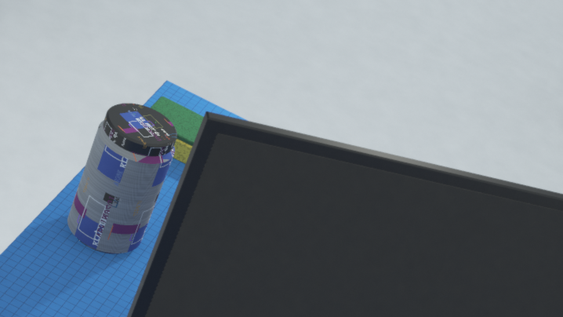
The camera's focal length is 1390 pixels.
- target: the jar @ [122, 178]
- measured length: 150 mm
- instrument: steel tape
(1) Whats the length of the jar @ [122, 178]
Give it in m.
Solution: 0.15 meters
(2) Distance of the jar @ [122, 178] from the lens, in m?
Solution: 1.33 meters
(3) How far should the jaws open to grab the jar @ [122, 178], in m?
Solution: 0.07 meters
